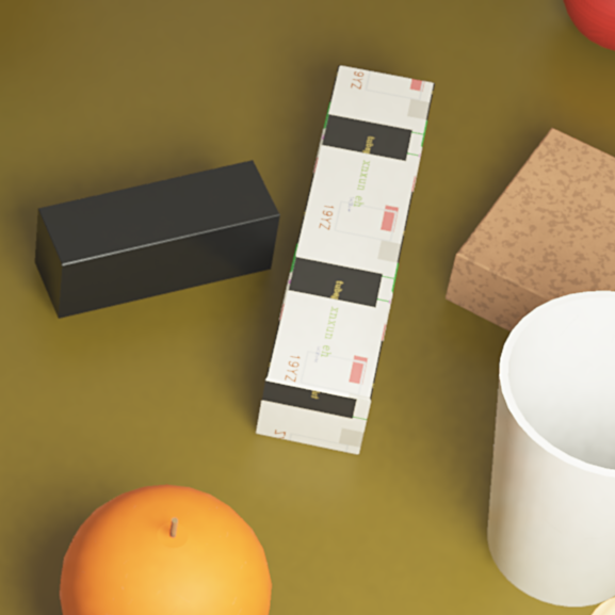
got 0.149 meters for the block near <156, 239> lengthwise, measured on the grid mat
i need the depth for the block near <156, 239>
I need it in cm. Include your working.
True size ~ 14.9 cm (given)
Edge pixels: (37, 266), (277, 210)
Apparent size = sqrt((277 - 37)**2 + (266 - 210)**2) = 246 px
Focal length ~ 2830 px
Depth = focal length * true size / apparent size = 2830 * 14.9 / 246 = 171.4 cm
